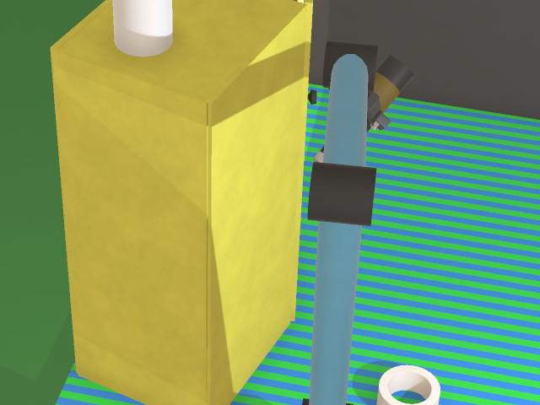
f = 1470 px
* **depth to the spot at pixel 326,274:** 2 meters
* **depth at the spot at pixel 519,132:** 3.2 meters
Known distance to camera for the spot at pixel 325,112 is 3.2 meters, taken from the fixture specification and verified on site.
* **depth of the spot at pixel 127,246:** 2.3 meters
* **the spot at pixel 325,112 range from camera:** 3.2 meters
